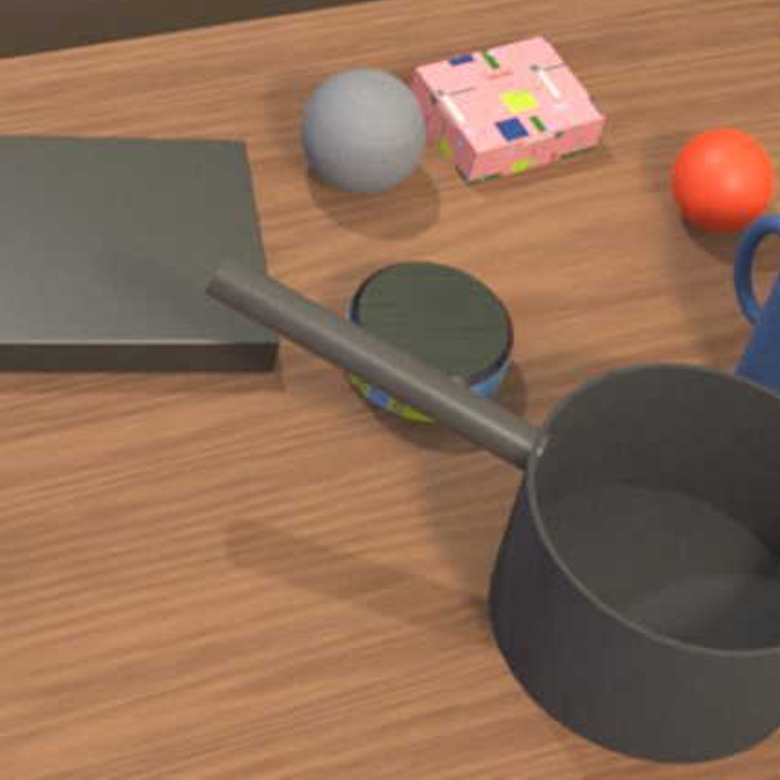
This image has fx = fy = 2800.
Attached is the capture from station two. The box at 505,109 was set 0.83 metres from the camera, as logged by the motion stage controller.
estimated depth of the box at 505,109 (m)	0.83
